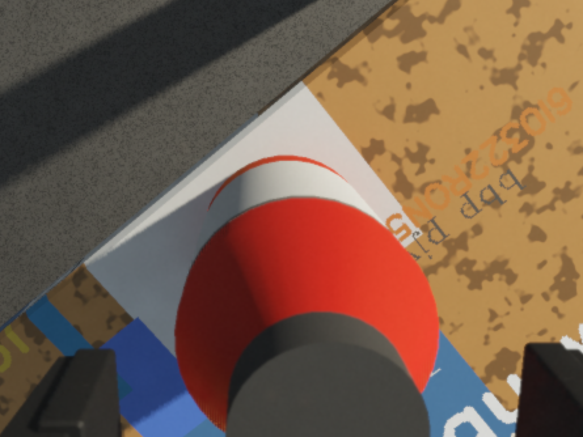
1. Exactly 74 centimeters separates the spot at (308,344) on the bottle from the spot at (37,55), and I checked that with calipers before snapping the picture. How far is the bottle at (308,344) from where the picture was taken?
about 7.2 centimeters
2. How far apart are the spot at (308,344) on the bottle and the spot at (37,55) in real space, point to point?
74 centimeters
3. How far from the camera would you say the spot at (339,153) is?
about 16 centimeters
